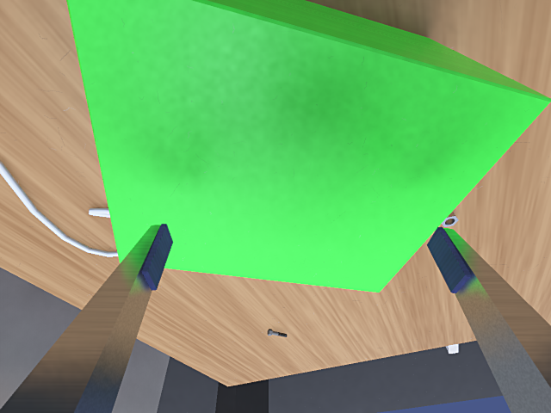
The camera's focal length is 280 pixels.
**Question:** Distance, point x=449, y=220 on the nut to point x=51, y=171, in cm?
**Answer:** 33.5 centimeters

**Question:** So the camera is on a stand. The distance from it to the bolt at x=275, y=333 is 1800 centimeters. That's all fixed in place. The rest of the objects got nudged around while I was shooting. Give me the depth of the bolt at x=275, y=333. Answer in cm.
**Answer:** Roughly 39.6 centimeters. The 1800 centimeters figure must have the wrong number or unit.

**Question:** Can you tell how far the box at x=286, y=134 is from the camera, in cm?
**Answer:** 9.5 centimeters

